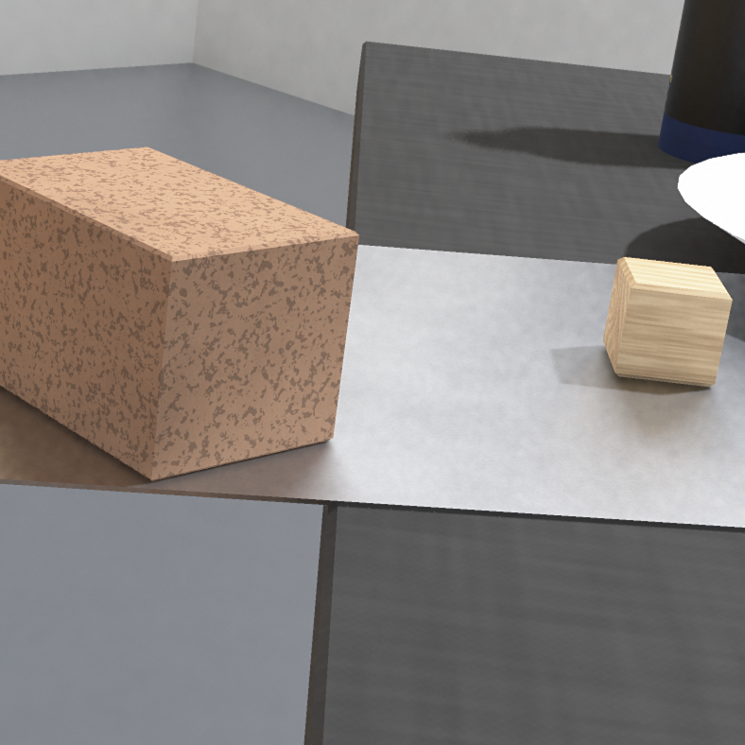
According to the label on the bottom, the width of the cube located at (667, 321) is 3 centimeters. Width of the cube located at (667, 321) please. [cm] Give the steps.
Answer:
Real size = 3.0 cm (as stated)
So the width is 3.0 cm.
